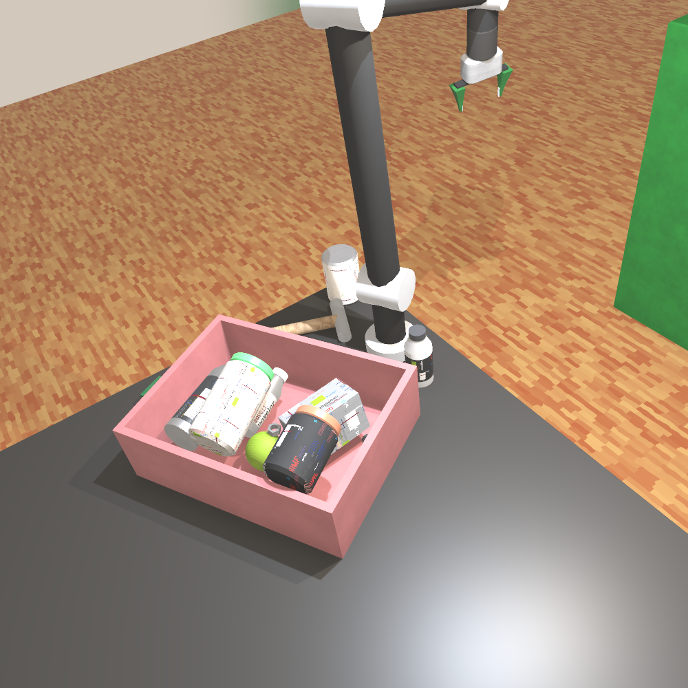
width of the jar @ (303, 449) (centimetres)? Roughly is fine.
Something like 8 centimeters.

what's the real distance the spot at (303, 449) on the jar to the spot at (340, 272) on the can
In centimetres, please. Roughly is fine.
Roughly 51 centimeters.

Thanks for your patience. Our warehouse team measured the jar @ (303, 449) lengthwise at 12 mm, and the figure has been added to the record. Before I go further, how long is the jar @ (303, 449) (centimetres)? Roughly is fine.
Roughly 12 centimeters. The 12 mm figure must have the wrong number or unit.

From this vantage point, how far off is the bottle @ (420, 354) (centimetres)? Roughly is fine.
It's roughly 117 centimeters from the lens.

